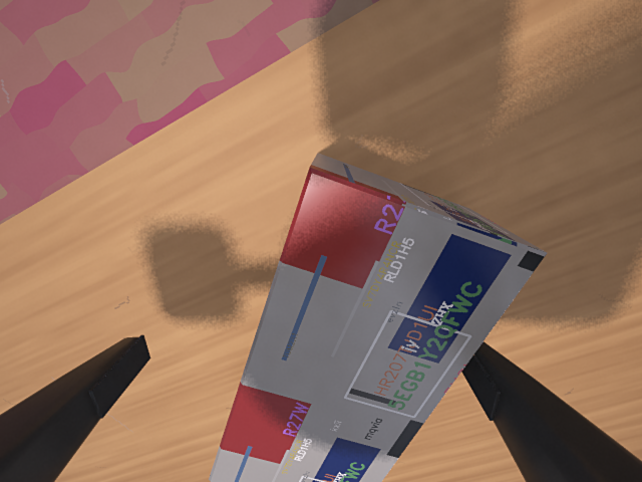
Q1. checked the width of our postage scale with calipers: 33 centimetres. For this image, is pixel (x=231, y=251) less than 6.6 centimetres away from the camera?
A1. no

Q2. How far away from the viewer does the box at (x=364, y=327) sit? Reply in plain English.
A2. The distance from the camera to the box at (x=364, y=327) is 6.6 centimetres.

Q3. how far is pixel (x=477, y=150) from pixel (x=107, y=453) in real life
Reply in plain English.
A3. The segment joining pixel (x=107, y=453) and pixel (x=477, y=150) has a length of 22.2 centimetres.

